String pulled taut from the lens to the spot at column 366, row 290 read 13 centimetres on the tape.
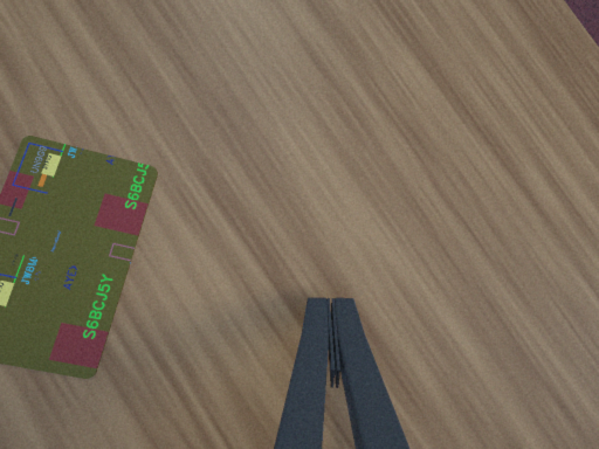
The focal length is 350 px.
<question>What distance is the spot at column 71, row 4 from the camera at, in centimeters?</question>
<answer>around 13 centimetres</answer>
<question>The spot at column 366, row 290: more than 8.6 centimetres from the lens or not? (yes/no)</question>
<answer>yes</answer>
